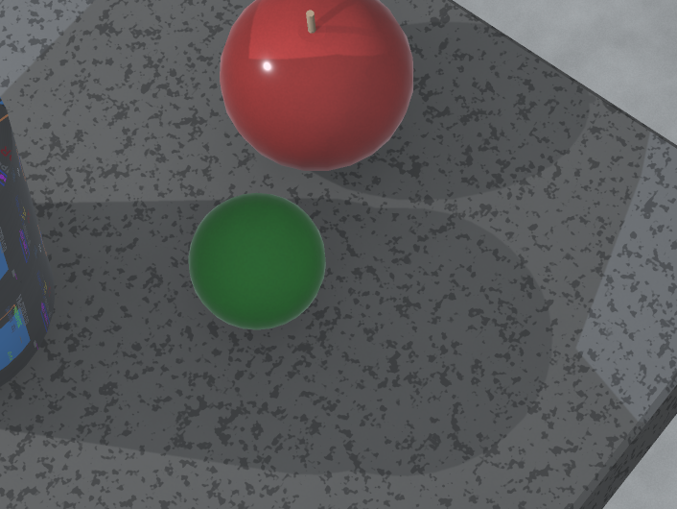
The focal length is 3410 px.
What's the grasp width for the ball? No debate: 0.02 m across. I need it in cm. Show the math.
Real size = 2.0 cm, as given
No estimate is needed, so the answer is 2.0 cm.
